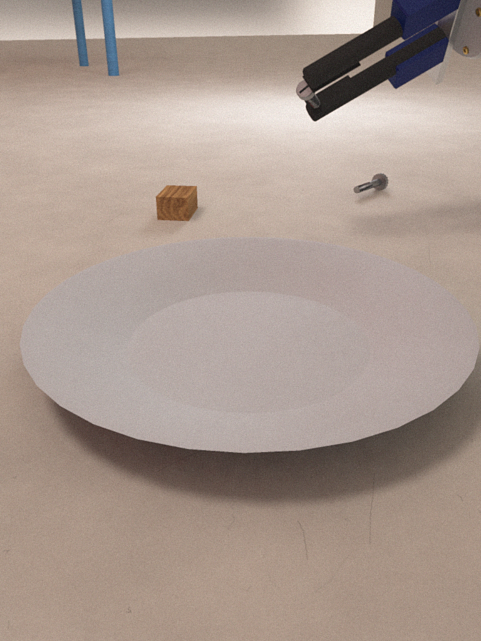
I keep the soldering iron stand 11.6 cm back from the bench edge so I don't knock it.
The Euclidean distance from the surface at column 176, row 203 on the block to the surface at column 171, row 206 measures 0.5 cm.
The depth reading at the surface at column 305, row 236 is 39.9 cm.
